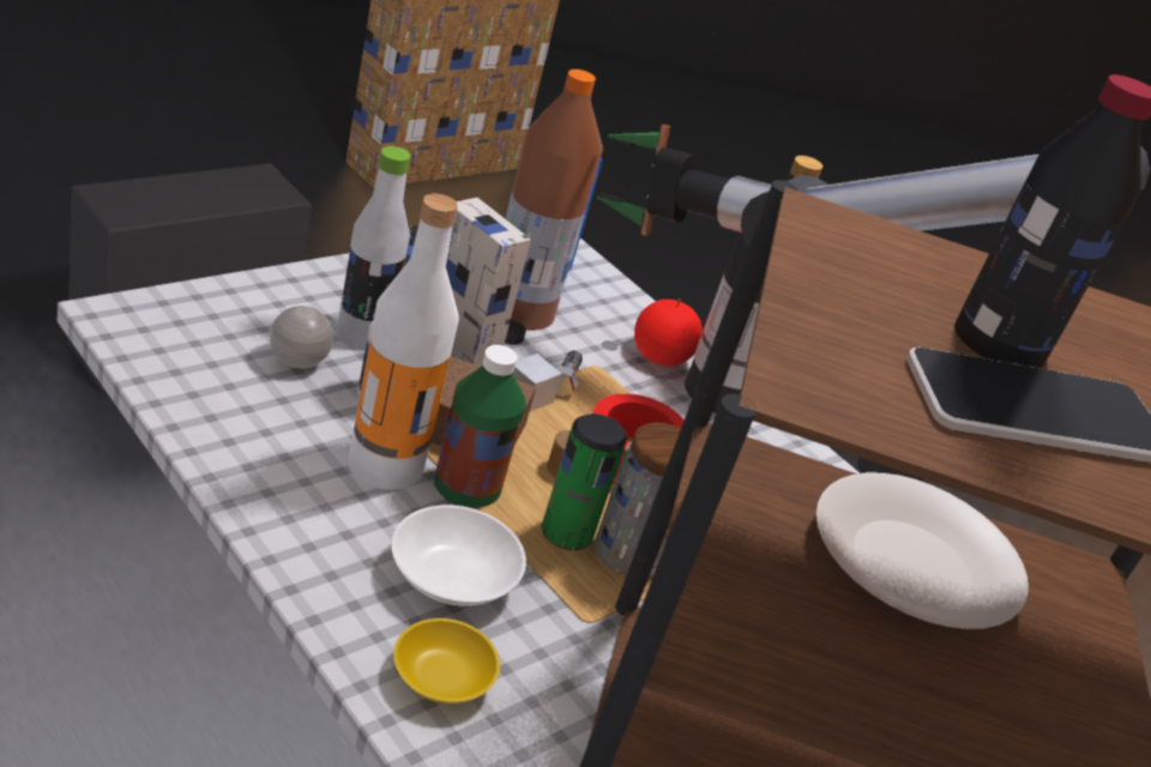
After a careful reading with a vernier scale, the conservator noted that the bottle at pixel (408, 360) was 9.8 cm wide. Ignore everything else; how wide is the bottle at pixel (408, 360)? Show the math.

Actual size = 9.8 cm, as given
No estimate is needed, so the answer is 9.8 cm.
